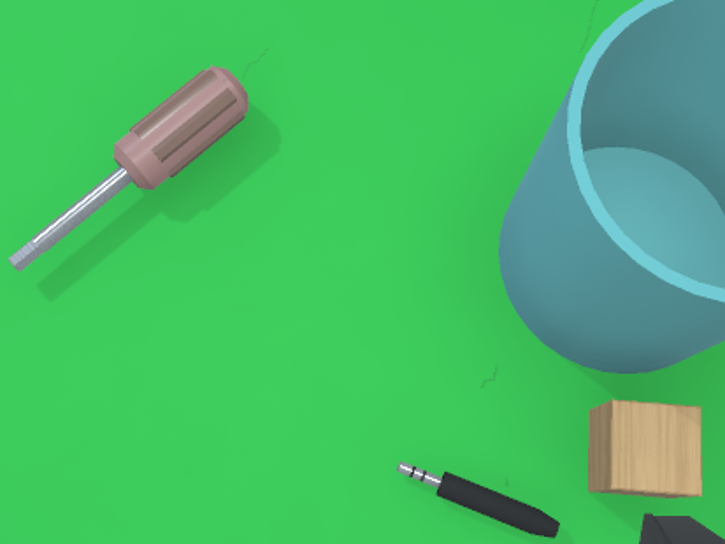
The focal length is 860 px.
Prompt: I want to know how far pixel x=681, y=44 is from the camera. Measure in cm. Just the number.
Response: 23

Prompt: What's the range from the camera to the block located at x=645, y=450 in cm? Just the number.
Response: 24.2

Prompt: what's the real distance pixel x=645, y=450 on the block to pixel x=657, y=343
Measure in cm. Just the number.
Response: 3.4

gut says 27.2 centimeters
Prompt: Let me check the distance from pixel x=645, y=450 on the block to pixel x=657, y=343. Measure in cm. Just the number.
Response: 3.4

